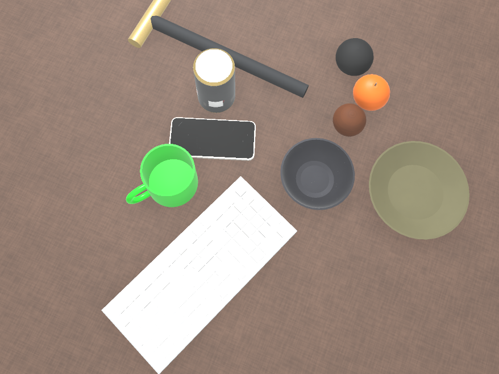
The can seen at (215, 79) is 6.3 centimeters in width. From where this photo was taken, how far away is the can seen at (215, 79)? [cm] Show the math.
Real size = 6.3 cm (from the question)
Endpoints: (195, 80), (235, 80)
Apparent size = 235 - 195 = 40 px
Focal length: about 590 px
Distance = focal length * real size / apparent size = 590 * 6.3 / 40 = 92.9 cm
